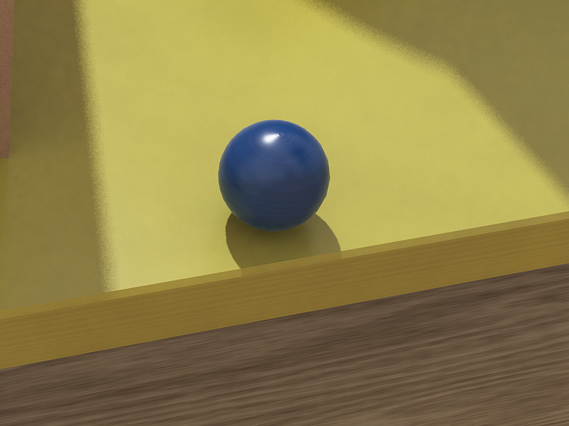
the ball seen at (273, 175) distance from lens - 62 centimeters
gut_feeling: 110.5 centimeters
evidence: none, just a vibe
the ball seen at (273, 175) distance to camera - 62 centimeters
